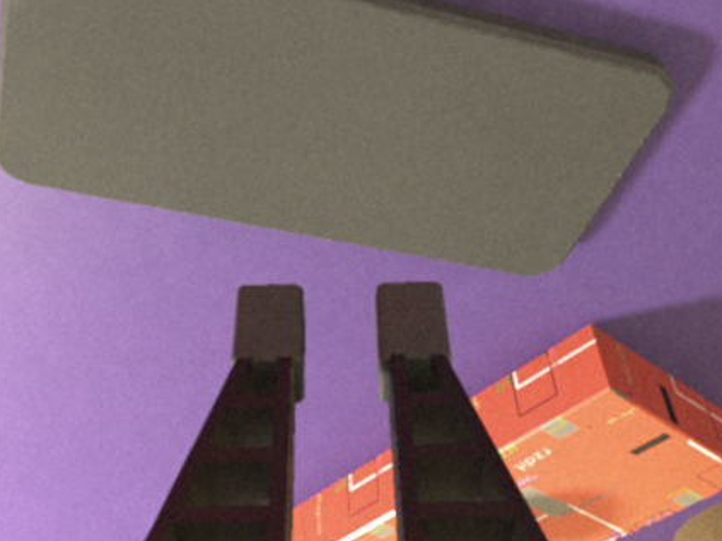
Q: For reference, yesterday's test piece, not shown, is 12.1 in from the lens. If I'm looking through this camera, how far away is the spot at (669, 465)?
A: 12.5 in
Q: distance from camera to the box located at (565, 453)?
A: 12.2 in
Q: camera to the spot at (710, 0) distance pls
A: 8.6 in
